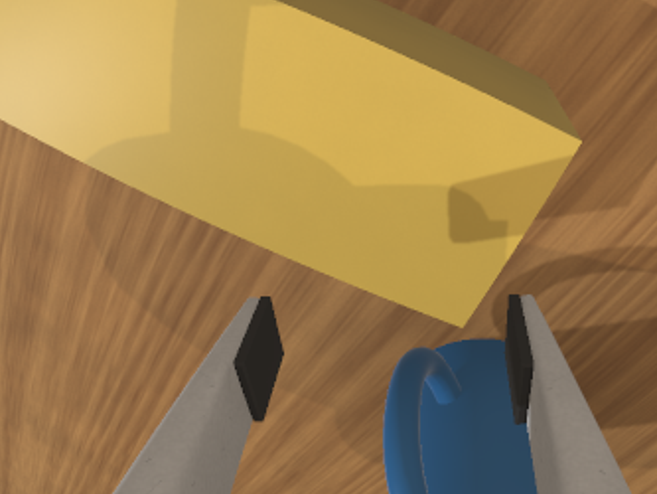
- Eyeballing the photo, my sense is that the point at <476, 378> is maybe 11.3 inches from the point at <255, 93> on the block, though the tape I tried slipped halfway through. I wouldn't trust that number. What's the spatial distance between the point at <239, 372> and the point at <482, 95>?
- roughly 2.9 inches
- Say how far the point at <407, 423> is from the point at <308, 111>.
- roughly 3.3 inches
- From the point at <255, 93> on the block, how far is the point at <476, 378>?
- roughly 5.1 inches
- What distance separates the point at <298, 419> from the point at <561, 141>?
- roughly 7.5 inches
